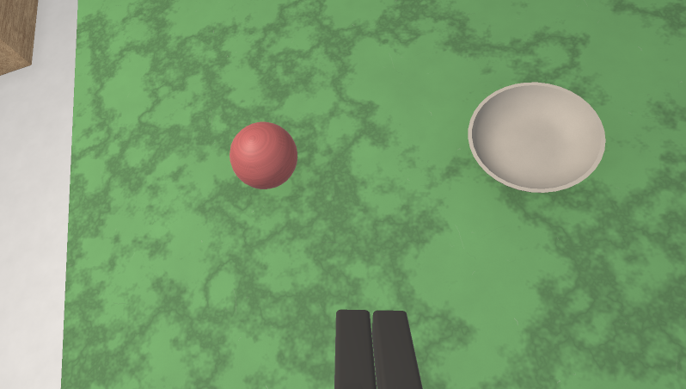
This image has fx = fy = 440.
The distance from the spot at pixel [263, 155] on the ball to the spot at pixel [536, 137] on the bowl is 8.7 inches.
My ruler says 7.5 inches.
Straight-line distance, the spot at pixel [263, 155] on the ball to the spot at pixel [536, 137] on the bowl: 7.5 inches.
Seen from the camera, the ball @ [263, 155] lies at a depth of 11.5 inches.
